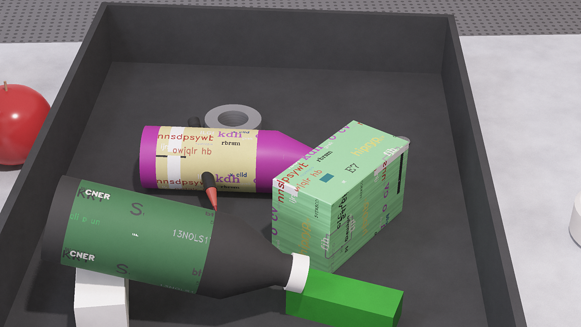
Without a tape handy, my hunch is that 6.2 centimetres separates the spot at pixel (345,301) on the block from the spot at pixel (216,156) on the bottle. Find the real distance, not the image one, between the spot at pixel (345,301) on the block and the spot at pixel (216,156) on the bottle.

Roughly 20.4 centimetres in a straight line.

